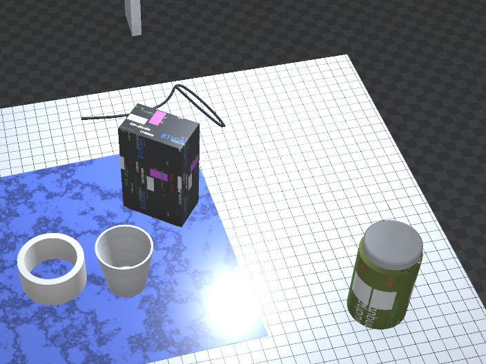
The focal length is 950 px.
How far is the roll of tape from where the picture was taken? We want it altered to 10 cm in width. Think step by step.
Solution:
Physical size ≈ 9.2 cm
Edges: (19, 273), (84, 265)
Apparent size = √((84 − 19)² + (273 − 265)²) = 65 px
Distance = focal length × physical size / apparent size = 950 × 9.2 / 65 = 134.5 cm
